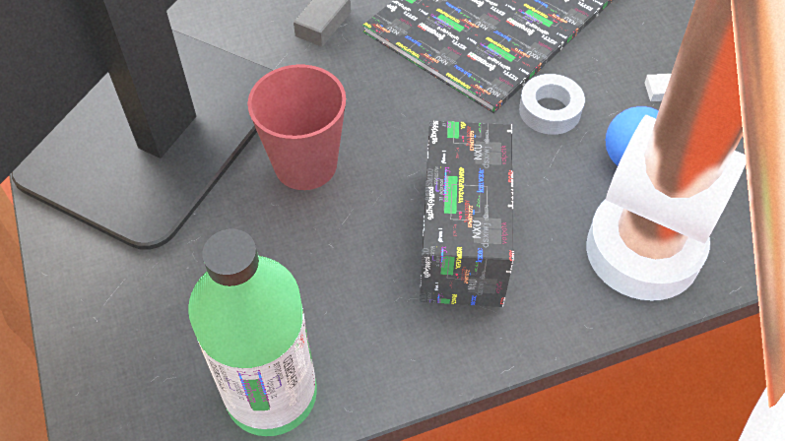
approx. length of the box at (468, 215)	14.5 centimetres
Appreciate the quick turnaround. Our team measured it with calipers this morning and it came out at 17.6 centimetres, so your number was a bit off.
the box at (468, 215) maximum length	17.6 centimetres
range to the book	105.1 centimetres
